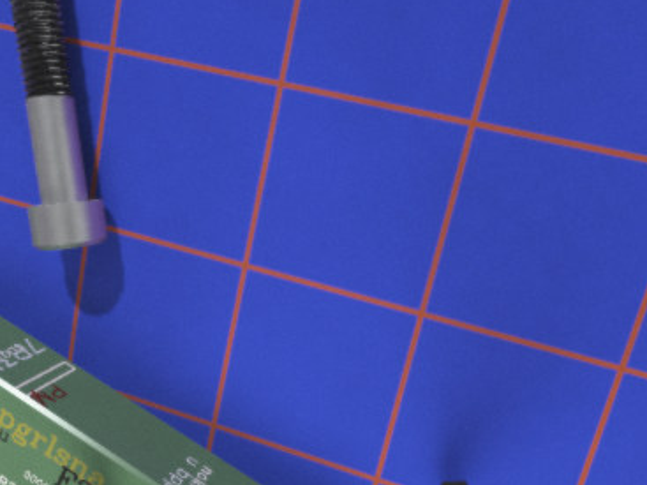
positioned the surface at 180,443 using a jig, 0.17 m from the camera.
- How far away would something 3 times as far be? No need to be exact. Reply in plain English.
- It works out to 0.51 m.
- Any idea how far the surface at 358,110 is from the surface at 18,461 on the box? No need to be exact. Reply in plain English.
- From the surface at 18,461 on the box to the surface at 358,110 it is 0.13 m.
